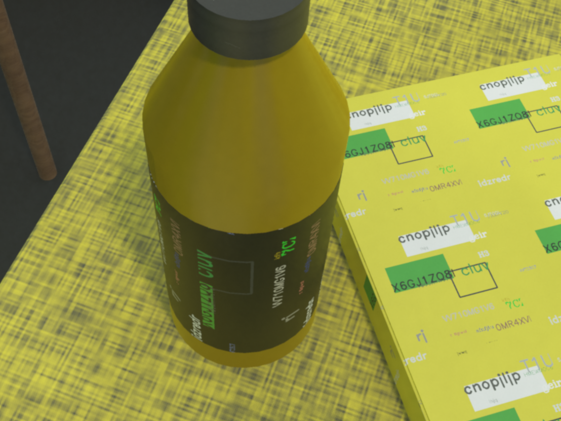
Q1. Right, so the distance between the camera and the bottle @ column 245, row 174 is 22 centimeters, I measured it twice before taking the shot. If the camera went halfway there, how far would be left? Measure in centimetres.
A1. 11 cm

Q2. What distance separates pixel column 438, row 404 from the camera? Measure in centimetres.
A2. Around 30 cm

